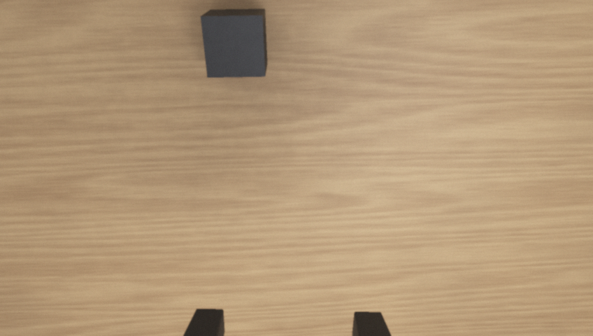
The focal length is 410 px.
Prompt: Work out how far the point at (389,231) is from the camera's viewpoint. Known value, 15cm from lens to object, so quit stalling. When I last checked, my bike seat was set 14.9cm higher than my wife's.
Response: 15cm

